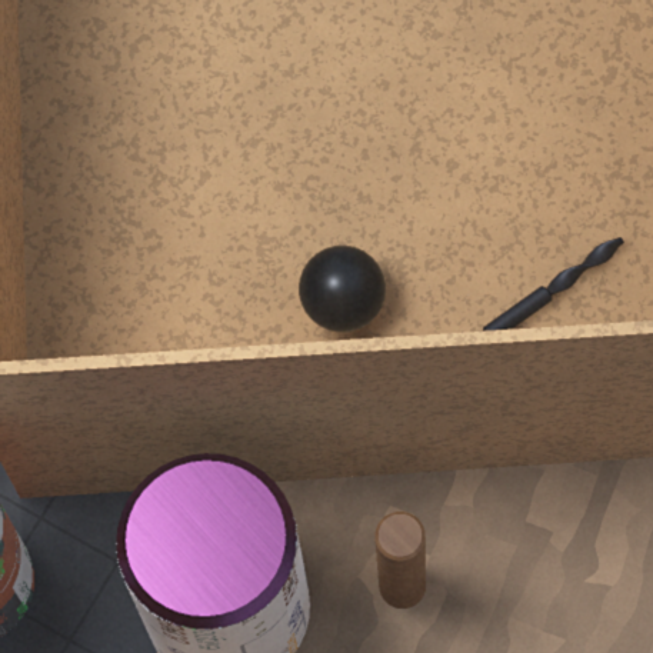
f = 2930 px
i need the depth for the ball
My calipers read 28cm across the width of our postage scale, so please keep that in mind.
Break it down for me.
Real size ~ 3.5 cm
Opposite edges: (311, 258), (372, 319)
Size in the image = sqrt((372 - 311)**2 + (319 - 258)**2) = 86 px
Distance = focal length * real size / size in the image = 2930 * 3.5 / 86 = 119.2 cm
